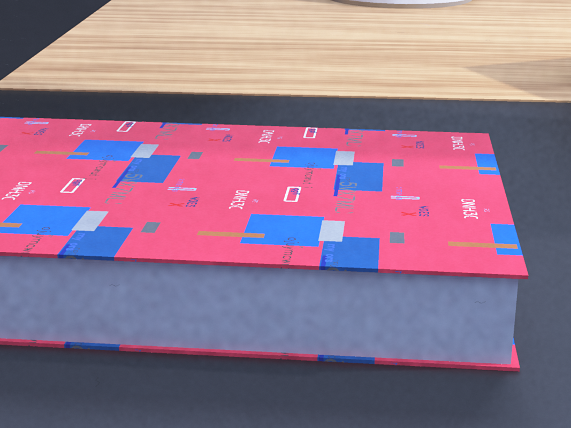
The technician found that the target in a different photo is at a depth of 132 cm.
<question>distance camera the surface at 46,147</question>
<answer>34 cm.</answer>
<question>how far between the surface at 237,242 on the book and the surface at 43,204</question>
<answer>6 cm.</answer>
